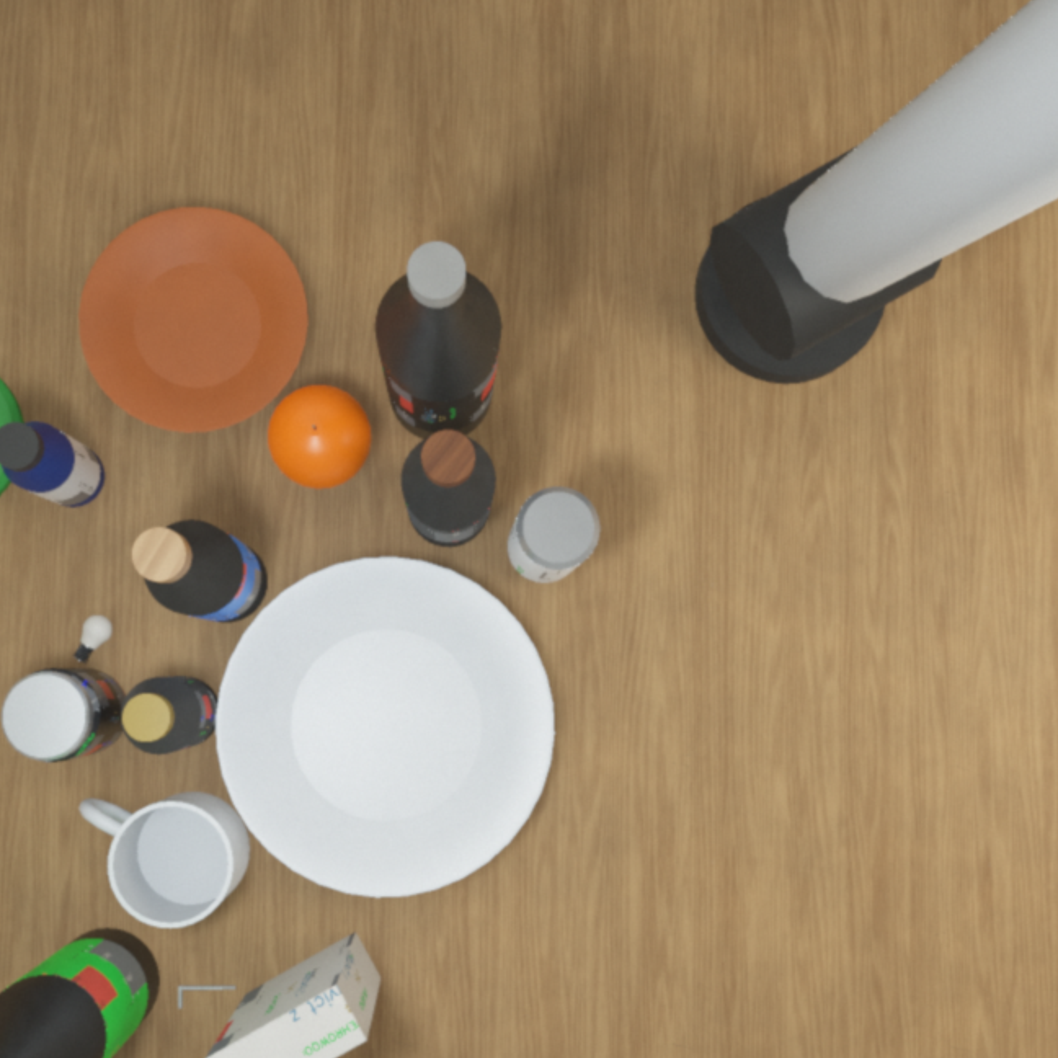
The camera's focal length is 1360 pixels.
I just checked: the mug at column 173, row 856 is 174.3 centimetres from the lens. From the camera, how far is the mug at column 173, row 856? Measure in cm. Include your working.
Distance from the camera = 174.3 cm, as given
Answer: 174.3 cm
